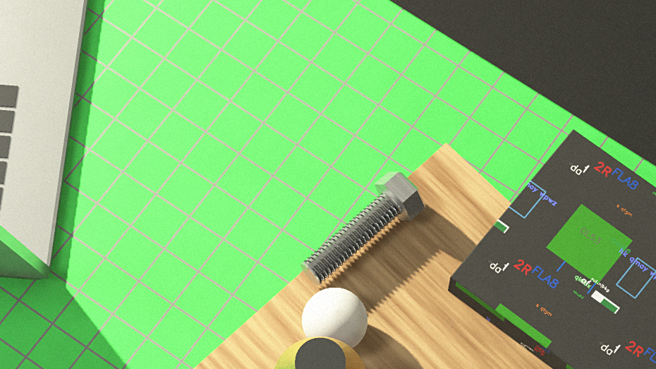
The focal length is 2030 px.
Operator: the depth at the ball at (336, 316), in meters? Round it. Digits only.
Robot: 1.3
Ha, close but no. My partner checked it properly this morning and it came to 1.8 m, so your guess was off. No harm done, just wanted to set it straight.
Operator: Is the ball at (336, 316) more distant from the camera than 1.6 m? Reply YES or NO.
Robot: YES
